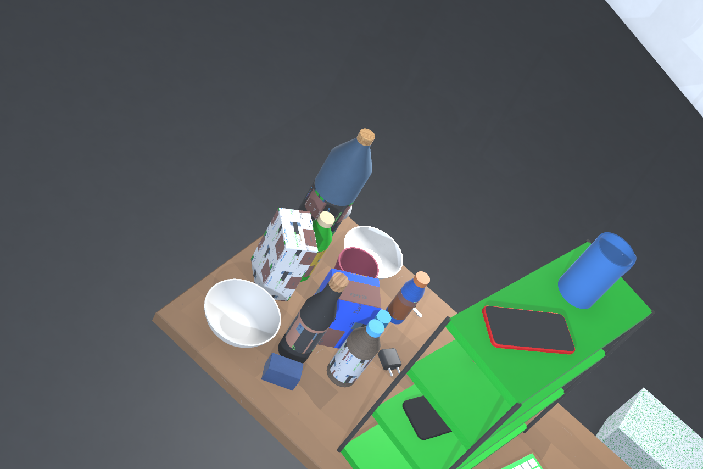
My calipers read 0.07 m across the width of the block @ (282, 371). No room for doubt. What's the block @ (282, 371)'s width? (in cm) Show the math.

Real size = 7.0 cm (as stated)
There's nothing to calculate: the width is 7.0 cm.
